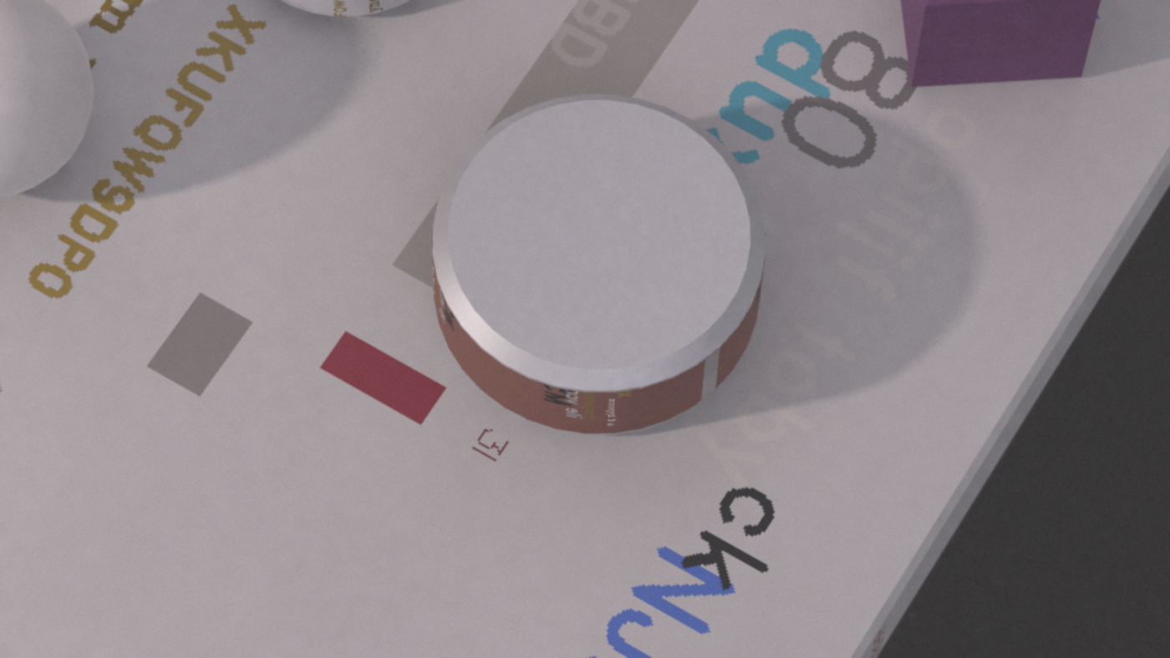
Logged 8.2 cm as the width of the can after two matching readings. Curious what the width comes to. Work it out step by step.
Physical span ≈ 8.2 cm (your figure)
No estimate is needed, so the answer is 8.2 cm.
